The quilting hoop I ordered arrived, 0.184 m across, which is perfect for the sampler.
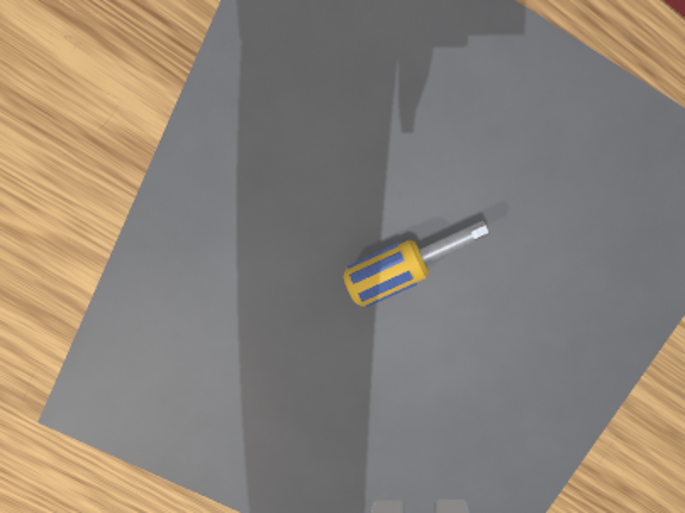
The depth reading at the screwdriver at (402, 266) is 0.382 m.
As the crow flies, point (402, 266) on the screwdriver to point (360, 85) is 0.11 m.
